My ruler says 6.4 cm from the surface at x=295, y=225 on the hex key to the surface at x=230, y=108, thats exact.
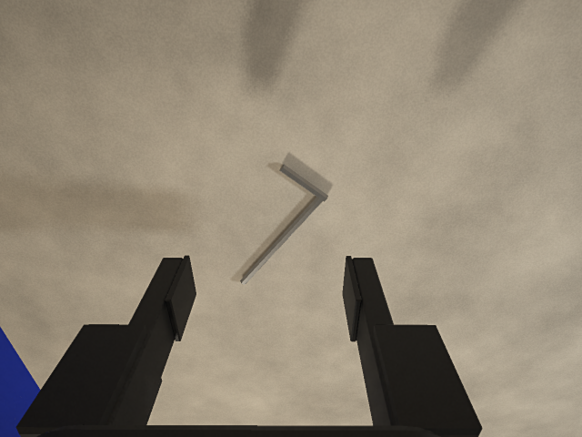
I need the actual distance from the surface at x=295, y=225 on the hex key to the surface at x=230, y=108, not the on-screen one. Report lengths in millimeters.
It's 64 mm, as stated.

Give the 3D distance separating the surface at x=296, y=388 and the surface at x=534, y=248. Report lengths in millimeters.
I get 182 mm.

